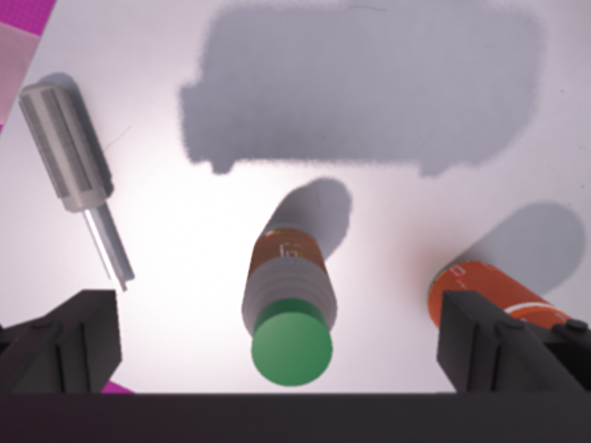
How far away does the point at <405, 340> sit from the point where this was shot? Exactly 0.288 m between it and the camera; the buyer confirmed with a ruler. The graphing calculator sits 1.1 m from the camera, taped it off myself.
0.288 m

